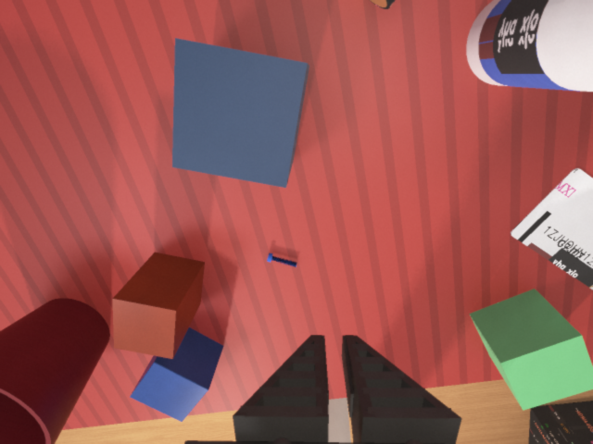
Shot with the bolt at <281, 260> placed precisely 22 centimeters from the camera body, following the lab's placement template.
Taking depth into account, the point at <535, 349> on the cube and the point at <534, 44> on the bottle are 16 centimeters apart.
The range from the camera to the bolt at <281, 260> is 22 centimeters.
